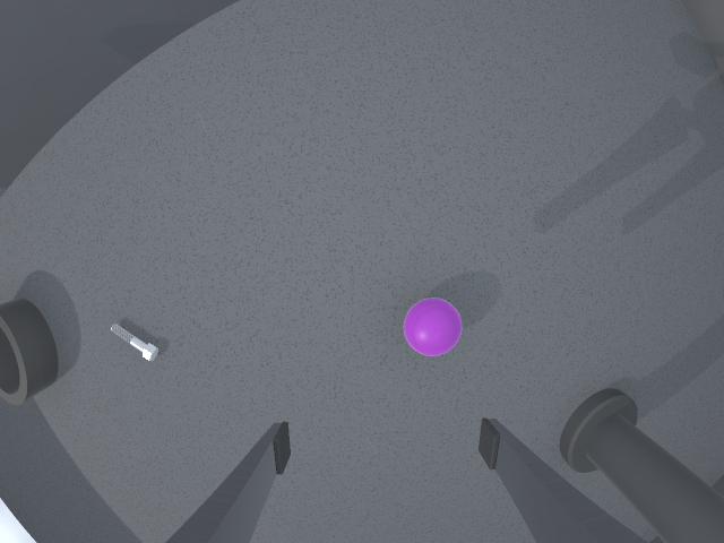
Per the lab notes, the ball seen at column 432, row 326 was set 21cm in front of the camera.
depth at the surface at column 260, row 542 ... 27.9cm
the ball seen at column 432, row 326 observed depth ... 21cm
